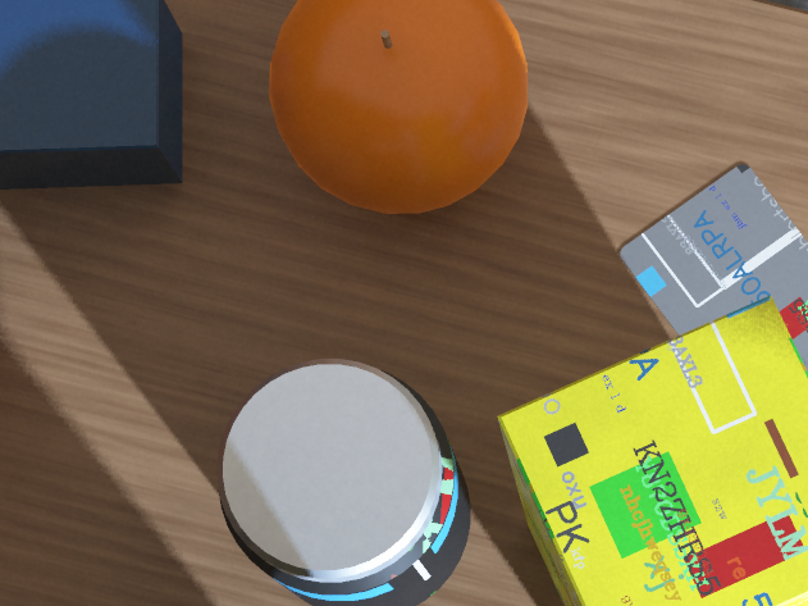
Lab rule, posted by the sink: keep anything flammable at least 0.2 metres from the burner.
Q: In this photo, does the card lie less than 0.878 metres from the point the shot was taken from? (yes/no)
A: Yes
